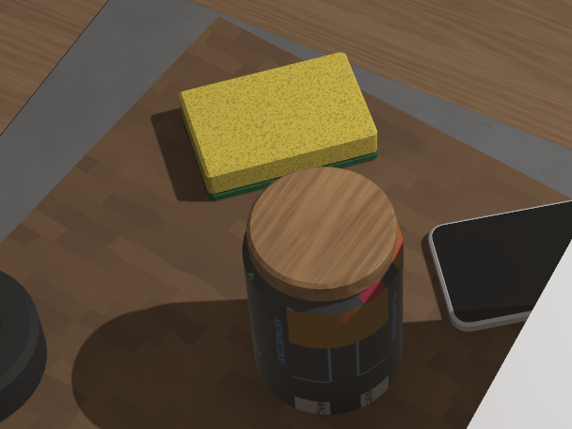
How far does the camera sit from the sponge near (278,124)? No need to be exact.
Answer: 105 cm
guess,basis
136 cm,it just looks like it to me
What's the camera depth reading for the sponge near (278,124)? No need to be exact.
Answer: 105 cm
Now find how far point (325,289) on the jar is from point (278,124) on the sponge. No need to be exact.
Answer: 21 cm
